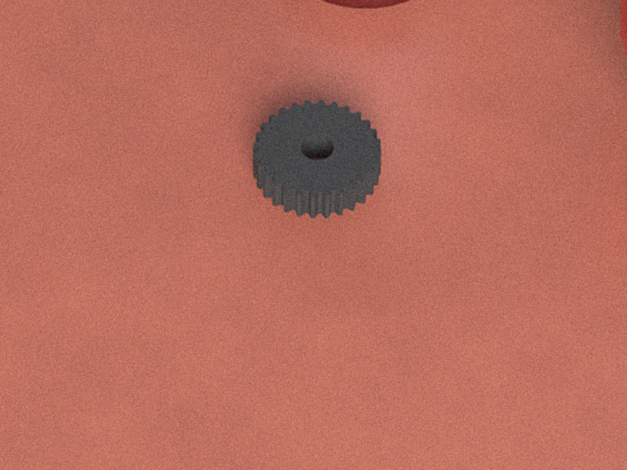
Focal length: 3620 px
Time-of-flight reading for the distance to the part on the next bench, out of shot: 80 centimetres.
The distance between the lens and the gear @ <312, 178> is 82.1 centimetres.
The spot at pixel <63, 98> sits 84.6 centimetres from the camera.
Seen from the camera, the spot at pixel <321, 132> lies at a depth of 82.9 centimetres.
